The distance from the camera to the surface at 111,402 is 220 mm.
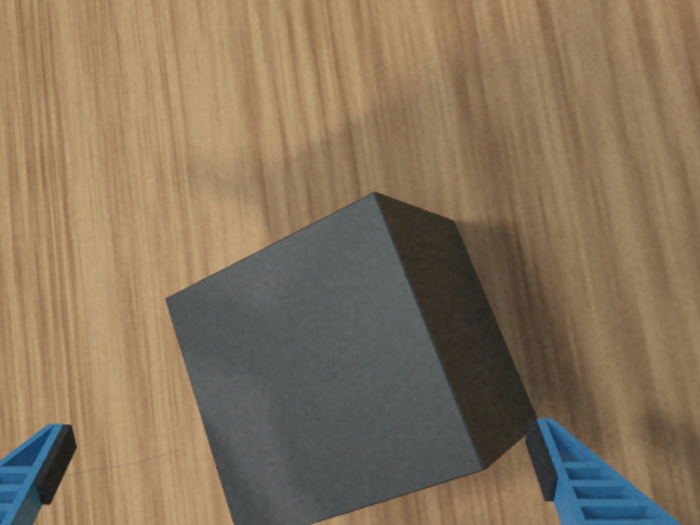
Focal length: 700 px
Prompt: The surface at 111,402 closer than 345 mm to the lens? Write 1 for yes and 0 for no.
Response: 1

